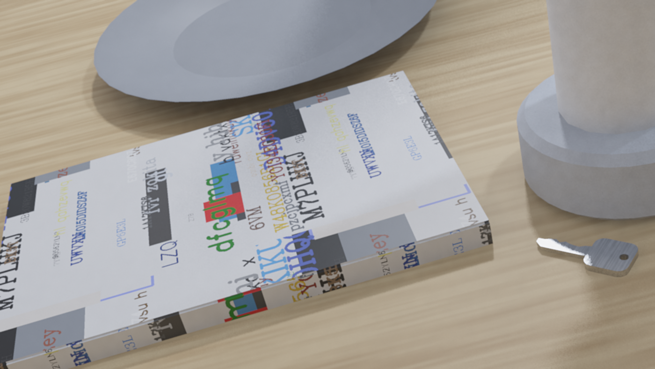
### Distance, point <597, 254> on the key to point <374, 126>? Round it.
around 15 centimetres

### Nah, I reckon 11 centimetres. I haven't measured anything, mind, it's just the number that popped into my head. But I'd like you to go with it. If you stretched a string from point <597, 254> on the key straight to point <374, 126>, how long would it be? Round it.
around 15 centimetres

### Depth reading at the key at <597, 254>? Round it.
around 42 centimetres

